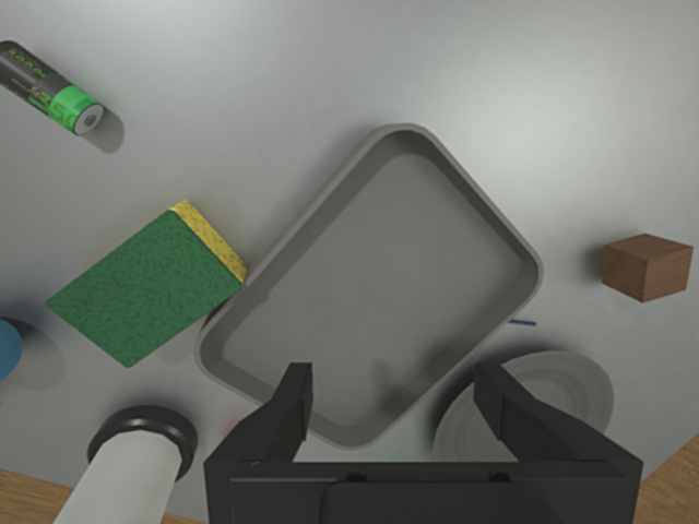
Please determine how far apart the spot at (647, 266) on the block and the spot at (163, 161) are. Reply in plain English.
The straight-line distance between the spot at (647, 266) on the block and the spot at (163, 161) is 0.4 m.

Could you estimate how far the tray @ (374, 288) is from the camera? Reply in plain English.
Measured from the camera, the tray @ (374, 288) is 0.3 m away.

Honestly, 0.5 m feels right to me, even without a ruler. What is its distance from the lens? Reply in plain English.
The tray @ (374, 288) has a depth from the camera of 0.3 m.

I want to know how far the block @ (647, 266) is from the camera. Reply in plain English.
The camera is separated from the block @ (647, 266) by 0.29 m.

